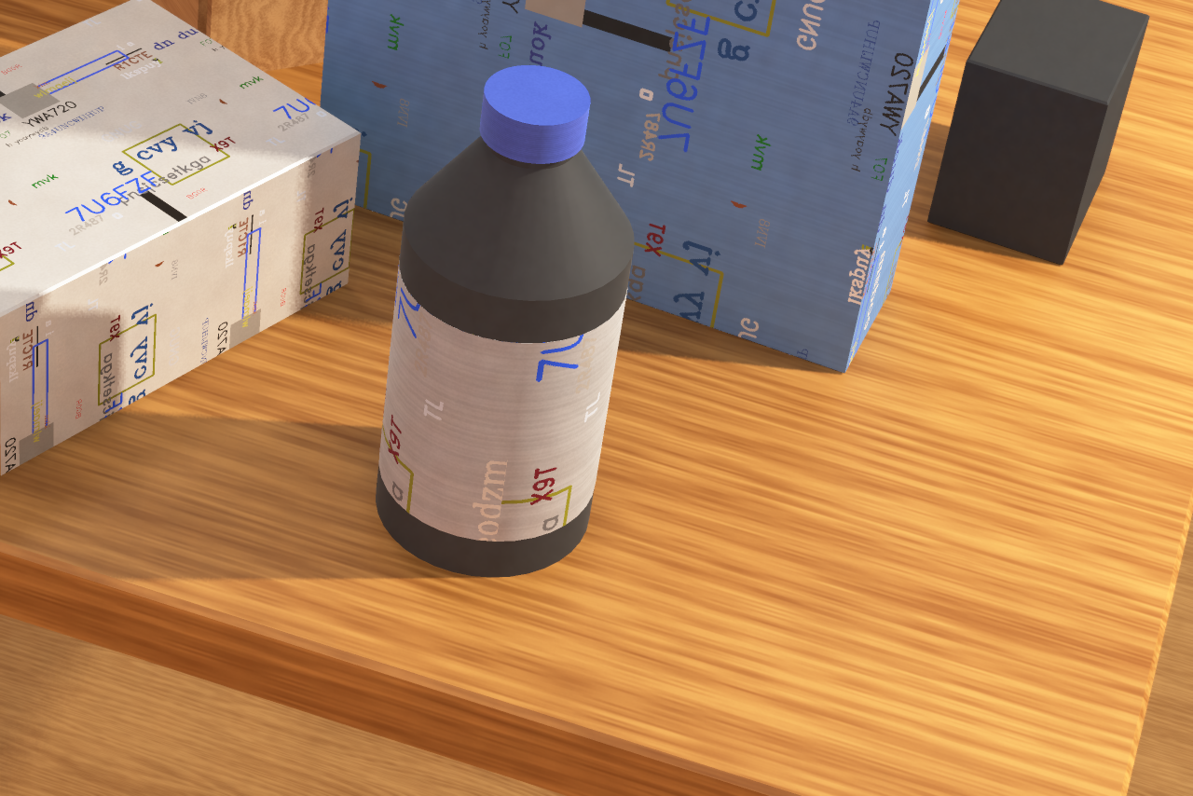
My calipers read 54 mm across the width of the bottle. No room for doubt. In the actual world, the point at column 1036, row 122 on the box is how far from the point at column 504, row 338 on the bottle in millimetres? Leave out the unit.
224
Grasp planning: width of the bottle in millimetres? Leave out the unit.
54
